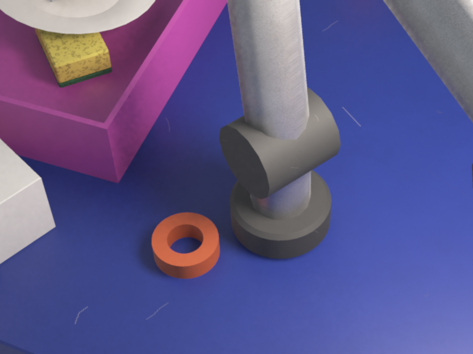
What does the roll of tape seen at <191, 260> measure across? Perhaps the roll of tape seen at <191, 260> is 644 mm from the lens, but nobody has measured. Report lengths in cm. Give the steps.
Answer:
Distance ≈ 88.4 cm
Edges: (152, 248), (219, 242)
Size in the image = √((219 - 152)² + (248 - 242)²) = 67 px
Focal length ≈ 1020 px
Real size = distance · size in the image / focal length = 88.4 · 67 / 1020 = 5.8 cm
